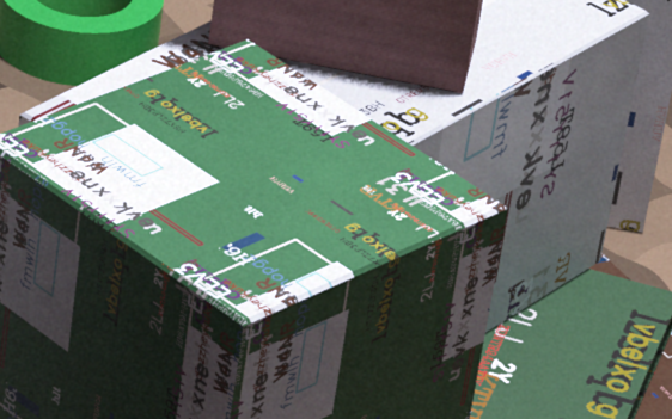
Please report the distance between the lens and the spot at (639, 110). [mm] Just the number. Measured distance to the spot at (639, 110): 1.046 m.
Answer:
1046
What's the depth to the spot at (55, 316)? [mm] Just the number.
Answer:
714
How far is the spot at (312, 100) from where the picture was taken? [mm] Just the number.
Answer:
739
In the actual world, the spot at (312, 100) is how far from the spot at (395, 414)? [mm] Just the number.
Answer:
60
